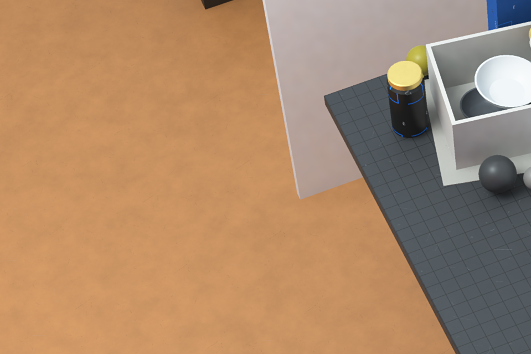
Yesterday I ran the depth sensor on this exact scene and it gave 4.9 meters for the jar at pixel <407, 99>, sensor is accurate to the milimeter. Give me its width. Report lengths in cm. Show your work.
Distance ~ 490.0 cm (given)
Endpoints: (389, 101), (426, 97)
Apparent size = sqrt((426 - 389)**2 + (101 - 97)**2) = 37 px
Focal length ~ 2110 px
Physical size = distance * apparent size / focal length = 490.0 * 37 / 2110 = 8.6 cm
